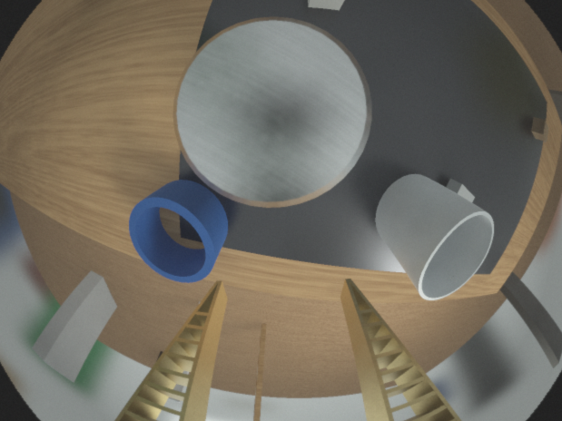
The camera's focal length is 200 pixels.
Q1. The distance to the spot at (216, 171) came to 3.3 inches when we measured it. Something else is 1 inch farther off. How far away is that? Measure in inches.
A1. 4.3 inches

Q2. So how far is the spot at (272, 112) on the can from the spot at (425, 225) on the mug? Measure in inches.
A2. 6.4 inches

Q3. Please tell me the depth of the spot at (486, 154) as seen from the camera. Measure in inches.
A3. 7.6 inches

